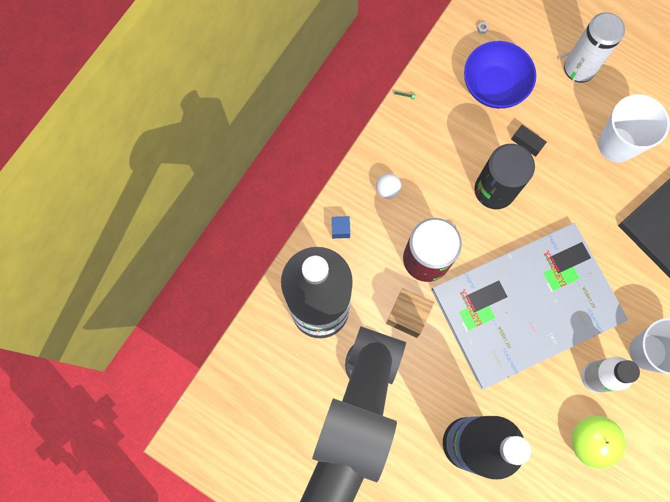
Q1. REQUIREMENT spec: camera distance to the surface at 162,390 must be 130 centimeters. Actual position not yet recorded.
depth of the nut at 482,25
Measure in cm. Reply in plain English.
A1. Looks like 125 centimeters.

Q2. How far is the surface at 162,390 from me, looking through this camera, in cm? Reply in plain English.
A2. The surface at 162,390 sits about 176.7 centimeters away.

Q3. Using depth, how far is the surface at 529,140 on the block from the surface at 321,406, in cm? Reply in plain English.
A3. Roughly 52.6 centimeters.

